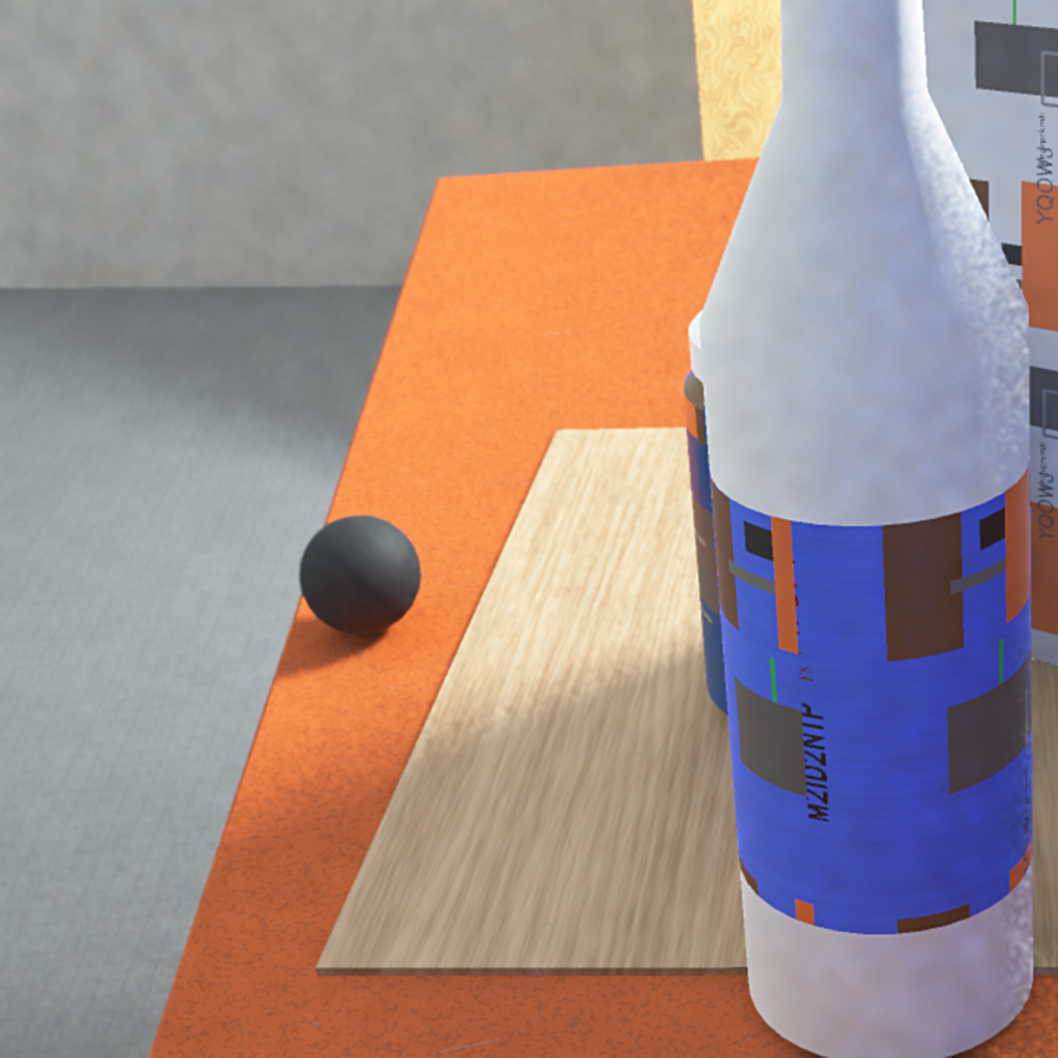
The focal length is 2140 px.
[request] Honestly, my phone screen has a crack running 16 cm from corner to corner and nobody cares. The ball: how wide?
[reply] 4.2 cm
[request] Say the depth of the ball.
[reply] 74.3 cm
